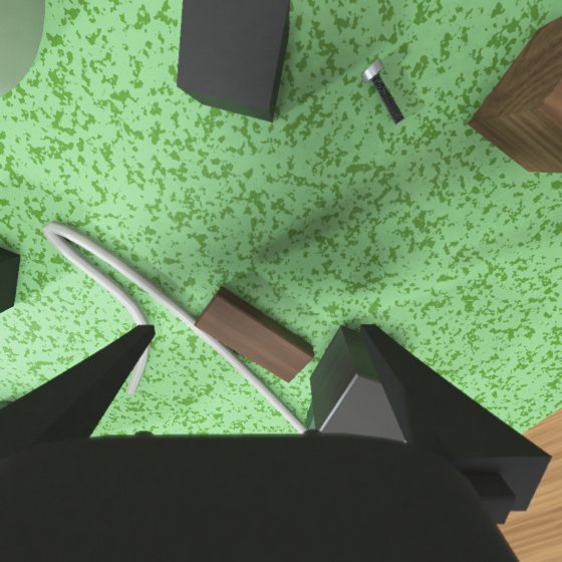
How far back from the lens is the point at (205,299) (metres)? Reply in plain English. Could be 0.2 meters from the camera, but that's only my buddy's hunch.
The camera sees the point at (205,299) at a depth of 0.174 meters.
